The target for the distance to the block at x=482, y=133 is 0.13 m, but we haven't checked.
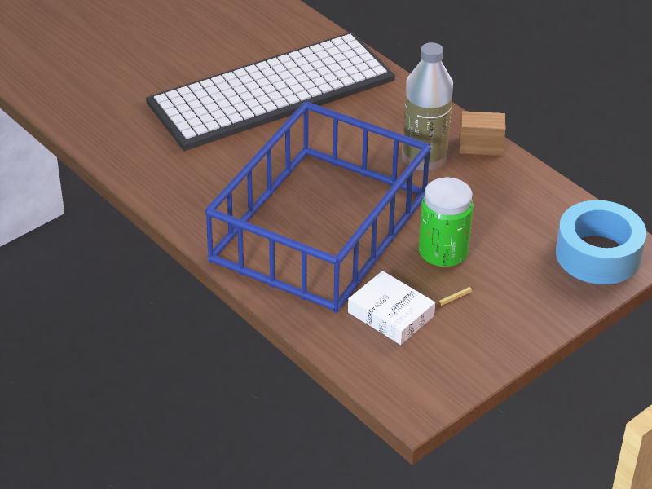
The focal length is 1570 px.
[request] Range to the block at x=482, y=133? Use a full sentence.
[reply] The camera is separated from the block at x=482, y=133 by 2.25 m.
